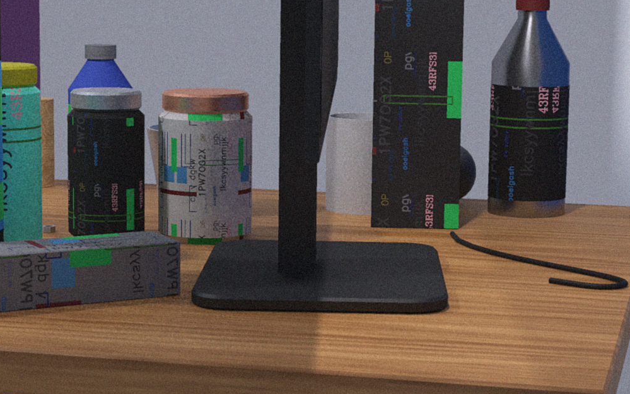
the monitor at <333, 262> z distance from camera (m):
1.219
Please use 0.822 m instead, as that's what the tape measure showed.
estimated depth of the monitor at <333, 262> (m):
0.822
